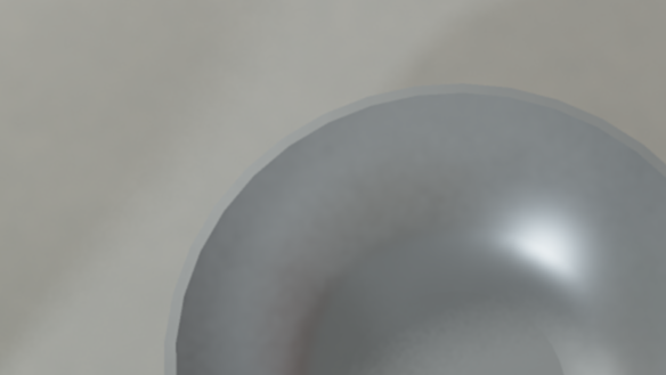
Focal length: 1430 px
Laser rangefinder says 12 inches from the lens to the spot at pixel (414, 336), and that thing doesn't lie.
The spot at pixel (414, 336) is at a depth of 12 inches.
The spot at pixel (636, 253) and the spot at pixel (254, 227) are 3 inches apart.
